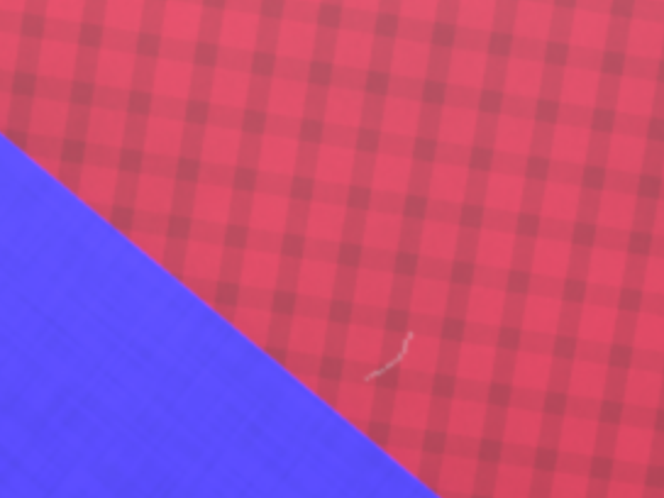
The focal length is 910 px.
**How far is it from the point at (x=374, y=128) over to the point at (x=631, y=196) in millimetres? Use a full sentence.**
The Euclidean distance from the point at (x=374, y=128) to the point at (x=631, y=196) measures 43 mm.

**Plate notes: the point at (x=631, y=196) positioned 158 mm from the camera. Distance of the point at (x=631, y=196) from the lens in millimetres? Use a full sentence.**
The point at (x=631, y=196) sits 158 mm from the camera.

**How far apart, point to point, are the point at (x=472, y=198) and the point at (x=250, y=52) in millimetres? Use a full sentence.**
The 3D distance between the point at (x=472, y=198) and the point at (x=250, y=52) comes to 43 mm.

